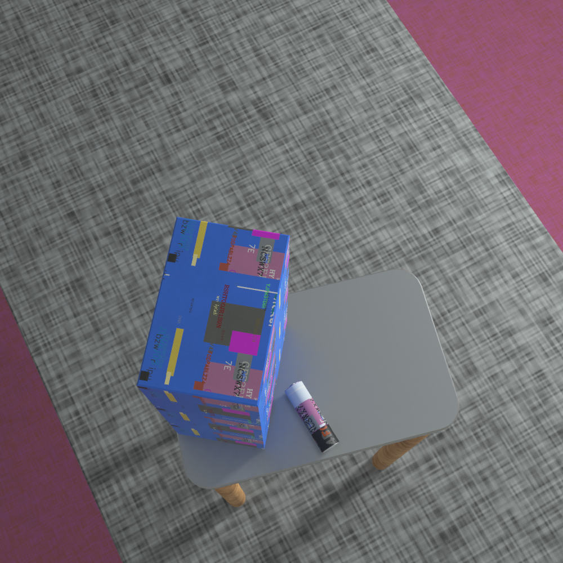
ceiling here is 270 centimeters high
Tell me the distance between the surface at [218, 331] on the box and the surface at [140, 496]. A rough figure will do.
50 centimeters or so.
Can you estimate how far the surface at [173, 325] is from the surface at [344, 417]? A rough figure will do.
20 centimeters or so.
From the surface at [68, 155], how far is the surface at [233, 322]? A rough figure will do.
I'd say 64 centimeters.
